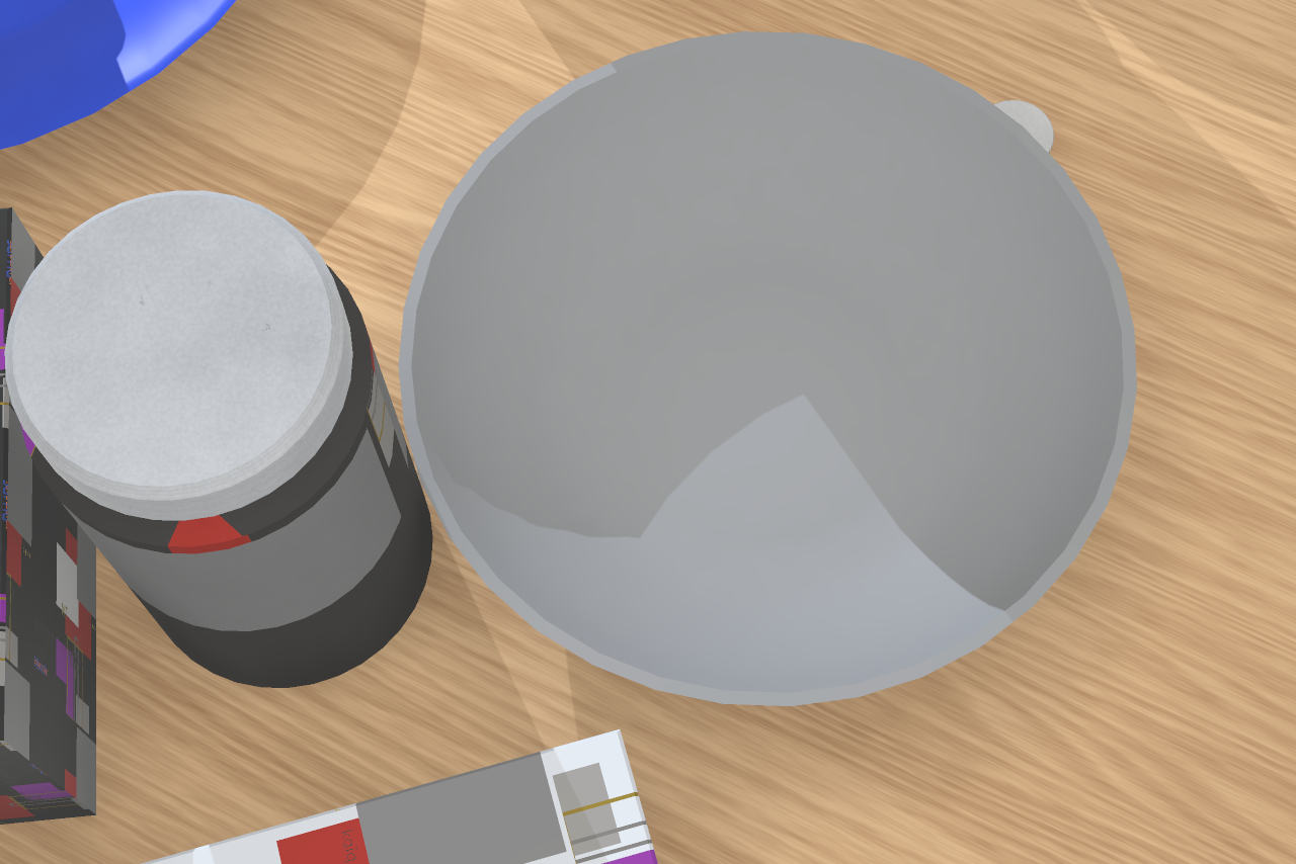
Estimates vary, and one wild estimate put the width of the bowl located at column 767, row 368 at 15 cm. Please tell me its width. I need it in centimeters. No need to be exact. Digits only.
17

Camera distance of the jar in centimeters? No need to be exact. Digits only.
40

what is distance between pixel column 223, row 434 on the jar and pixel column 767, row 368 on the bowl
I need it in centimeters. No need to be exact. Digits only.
17

